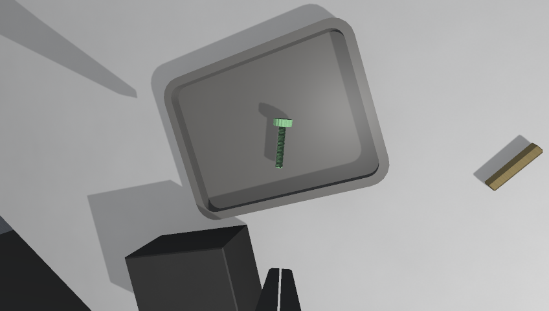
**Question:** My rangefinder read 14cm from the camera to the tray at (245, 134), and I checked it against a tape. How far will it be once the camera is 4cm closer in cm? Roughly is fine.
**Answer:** 10cm

